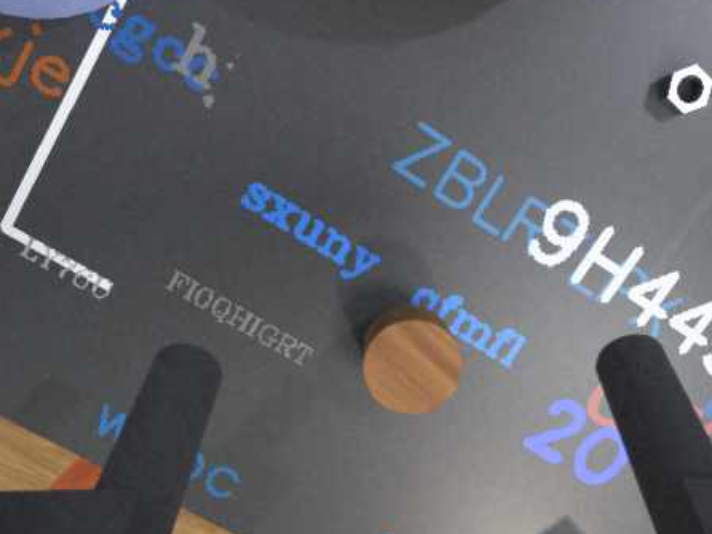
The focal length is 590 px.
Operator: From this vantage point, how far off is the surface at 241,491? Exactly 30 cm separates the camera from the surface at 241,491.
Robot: 30 cm.
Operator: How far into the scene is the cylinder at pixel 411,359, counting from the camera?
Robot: 25.5 cm.
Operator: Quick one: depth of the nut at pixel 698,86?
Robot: 25.8 cm.
